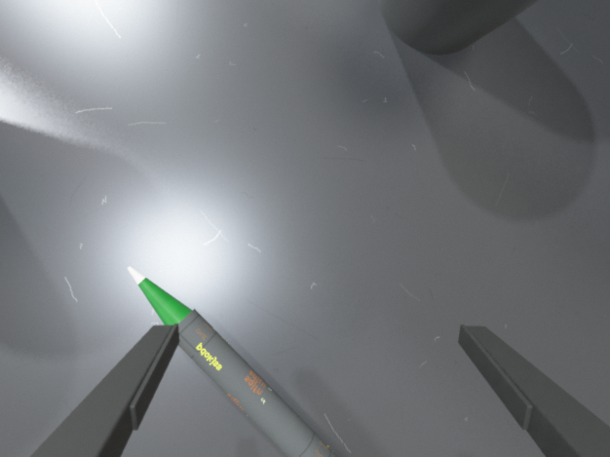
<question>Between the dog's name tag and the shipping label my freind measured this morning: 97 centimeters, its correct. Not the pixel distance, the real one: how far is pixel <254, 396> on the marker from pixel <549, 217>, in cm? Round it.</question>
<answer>Roughly 17 centimeters</answer>
